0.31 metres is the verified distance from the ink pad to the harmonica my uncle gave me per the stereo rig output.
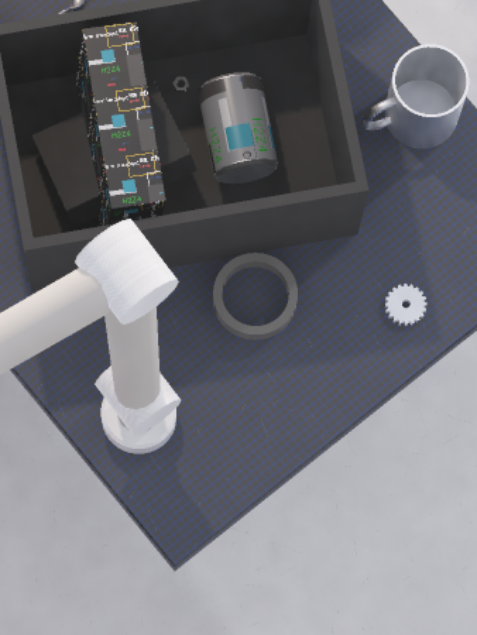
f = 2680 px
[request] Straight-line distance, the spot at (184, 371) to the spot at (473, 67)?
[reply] Straight-line distance, the spot at (184, 371) to the spot at (473, 67): 0.94 metres.
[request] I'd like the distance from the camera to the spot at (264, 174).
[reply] The range from the camera to the spot at (264, 174) is 3.08 metres.
